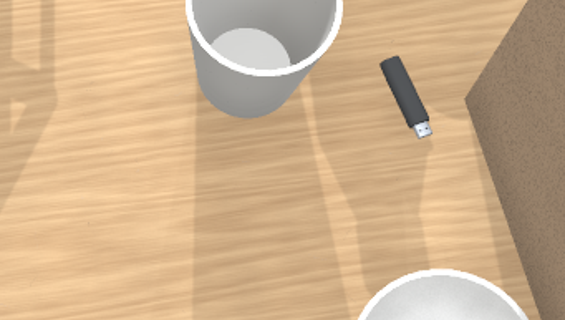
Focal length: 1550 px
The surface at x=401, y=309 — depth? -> 30.1 inches
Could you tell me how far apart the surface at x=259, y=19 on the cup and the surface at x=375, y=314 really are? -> 6.4 inches
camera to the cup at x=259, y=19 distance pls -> 31.4 inches
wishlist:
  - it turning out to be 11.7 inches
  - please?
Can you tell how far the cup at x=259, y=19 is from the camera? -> 31.4 inches
